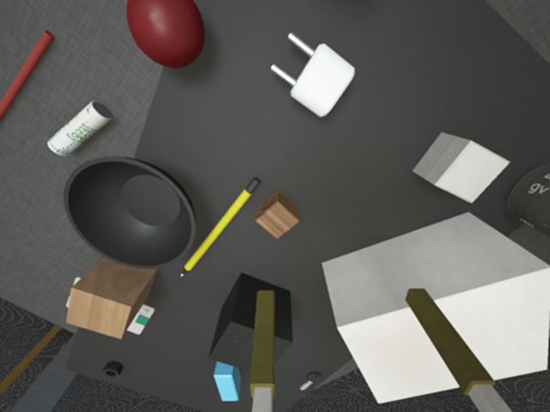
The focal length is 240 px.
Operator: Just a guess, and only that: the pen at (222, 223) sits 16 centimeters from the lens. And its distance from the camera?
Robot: Roughly 20 centimeters.
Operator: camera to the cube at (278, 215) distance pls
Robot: It's roughly 18 centimeters from the lens.
